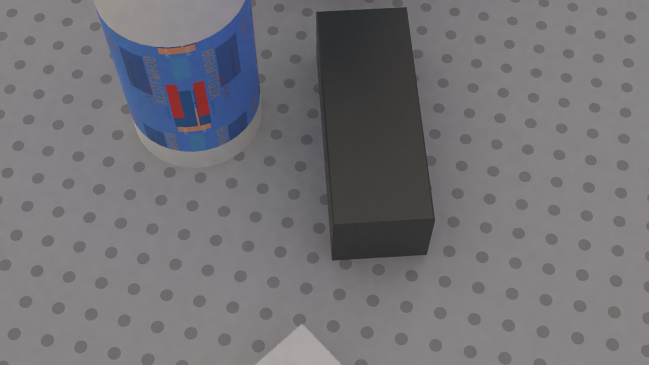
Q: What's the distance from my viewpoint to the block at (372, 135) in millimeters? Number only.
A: 398
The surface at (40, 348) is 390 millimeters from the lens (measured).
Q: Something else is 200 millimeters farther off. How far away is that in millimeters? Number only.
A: 590
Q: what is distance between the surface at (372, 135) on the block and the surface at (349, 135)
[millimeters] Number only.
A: 10
